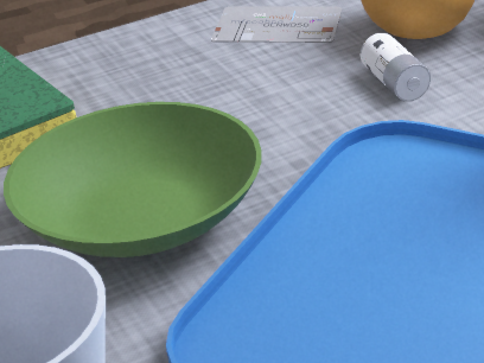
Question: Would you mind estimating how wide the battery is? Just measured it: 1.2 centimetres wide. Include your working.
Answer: Physical size = 1.2 cm (your figure)
So the width is 1.2 cm.
